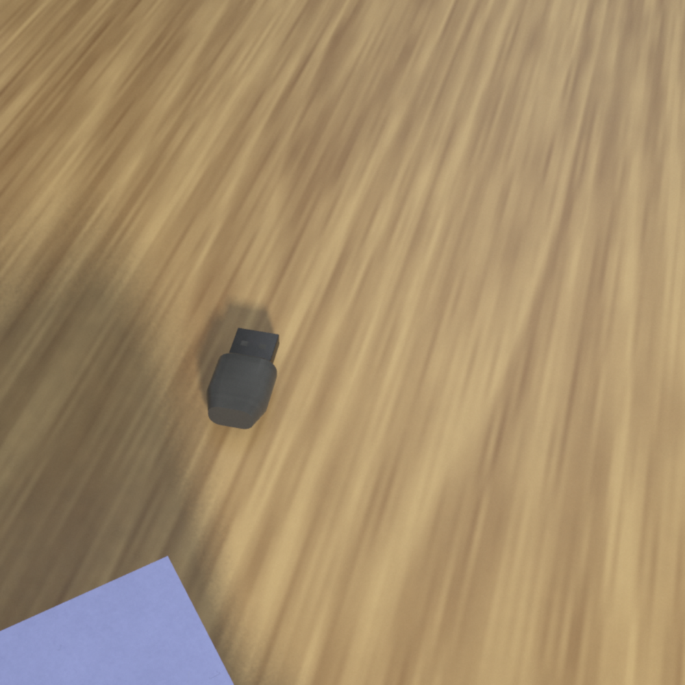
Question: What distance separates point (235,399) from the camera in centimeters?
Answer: About 27.2 centimetres

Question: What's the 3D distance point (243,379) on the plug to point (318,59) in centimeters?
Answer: About 17.3 centimetres

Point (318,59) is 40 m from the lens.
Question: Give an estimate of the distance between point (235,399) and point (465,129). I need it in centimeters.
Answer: About 15.4 centimetres

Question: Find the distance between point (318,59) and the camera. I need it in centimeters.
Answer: About 40 centimetres, going by the photo. Is 40 m a typo?

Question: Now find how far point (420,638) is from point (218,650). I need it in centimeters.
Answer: About 4.6 centimetres

